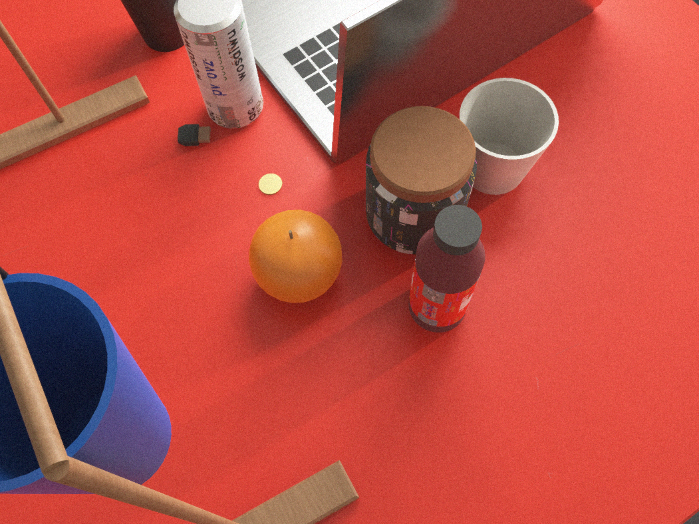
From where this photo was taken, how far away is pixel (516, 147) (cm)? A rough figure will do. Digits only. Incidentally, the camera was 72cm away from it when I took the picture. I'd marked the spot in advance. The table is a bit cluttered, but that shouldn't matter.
72

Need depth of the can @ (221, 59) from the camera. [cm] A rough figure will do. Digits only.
65

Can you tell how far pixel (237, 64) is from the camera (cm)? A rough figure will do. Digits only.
66

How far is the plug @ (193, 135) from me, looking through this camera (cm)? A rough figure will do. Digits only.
74

